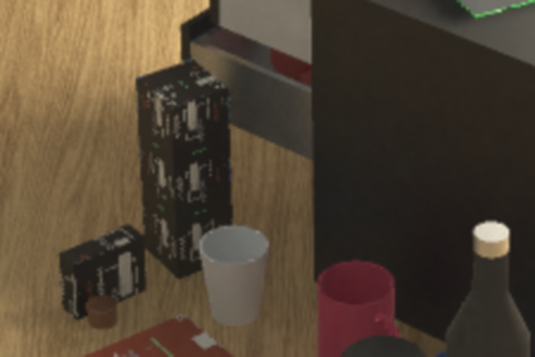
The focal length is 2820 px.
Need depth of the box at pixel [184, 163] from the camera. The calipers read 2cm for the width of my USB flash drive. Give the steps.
Physical size ~ 9.6 cm
Edge pixels: (140, 171), (230, 166)
Size in the image = sqrt((230 - 140)**2 + (171 - 166)**2) = 90 px
Distance from the camera = focal length * physical size / size in the image = 2820 * 9.6 / 90 = 300.8 cm
